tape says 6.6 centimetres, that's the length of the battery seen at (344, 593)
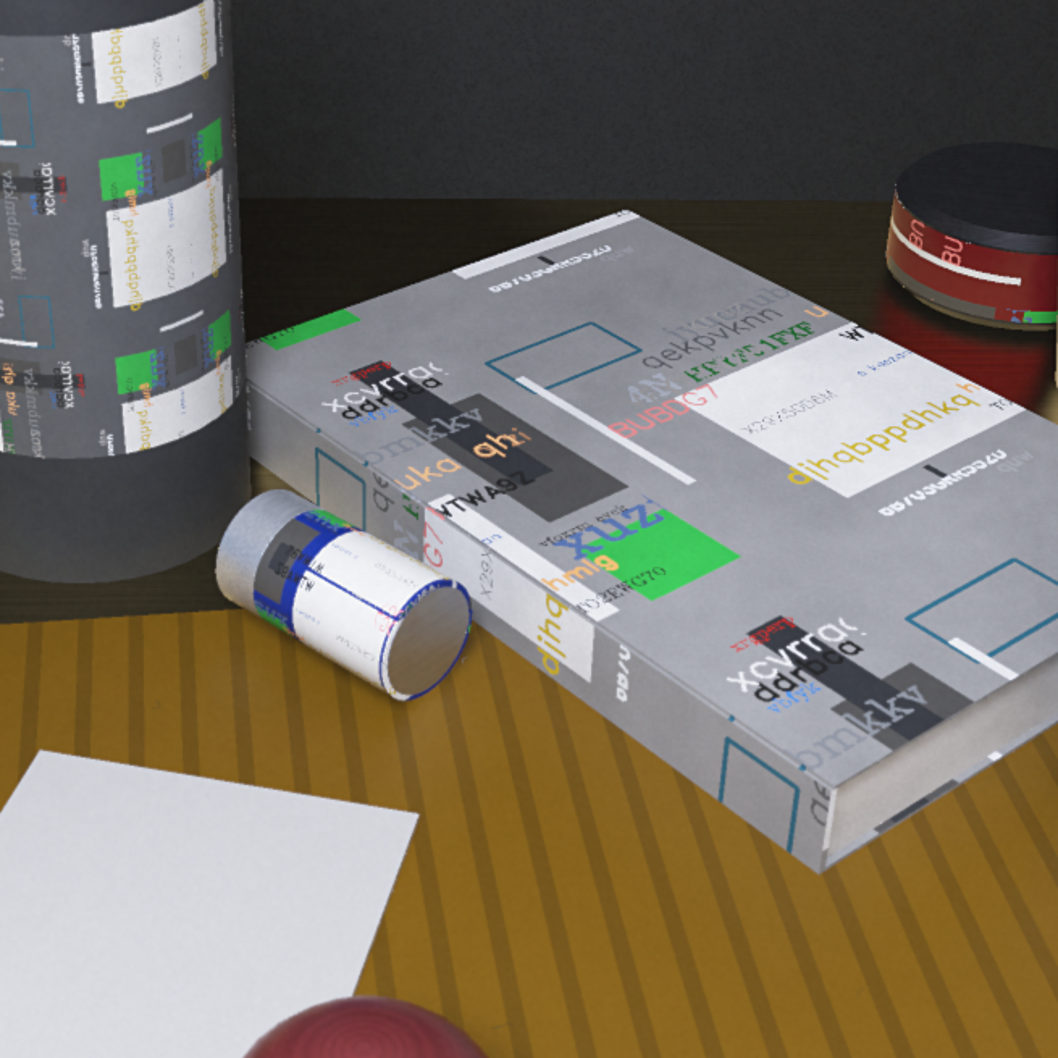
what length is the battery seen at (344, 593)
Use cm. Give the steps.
Real size: about 6.6 cm (your figure)
There's nothing to calculate: the length is 6.6 cm.
